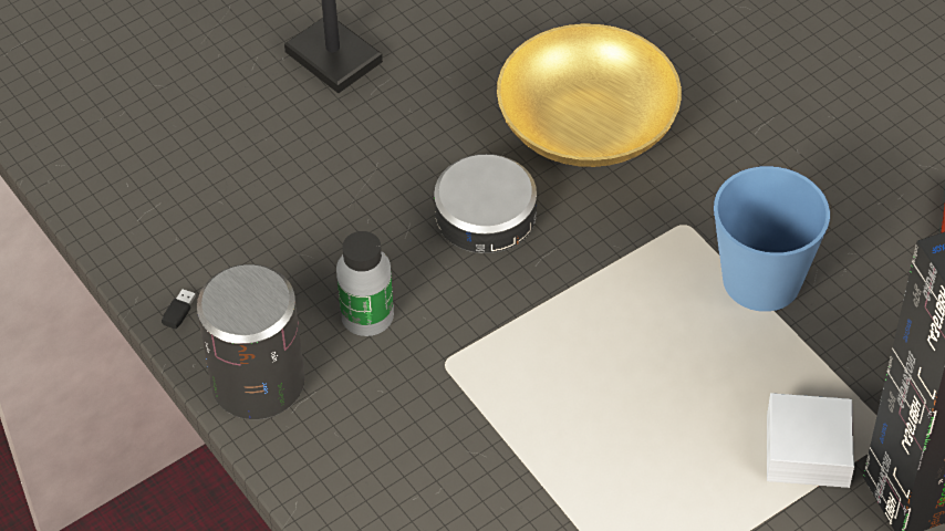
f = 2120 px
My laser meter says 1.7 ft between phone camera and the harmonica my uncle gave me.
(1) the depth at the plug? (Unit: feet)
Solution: About 5.6 ft
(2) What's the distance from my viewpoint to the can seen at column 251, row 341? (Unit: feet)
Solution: About 5.2 ft
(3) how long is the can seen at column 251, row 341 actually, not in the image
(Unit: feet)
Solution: About 0.4 ft
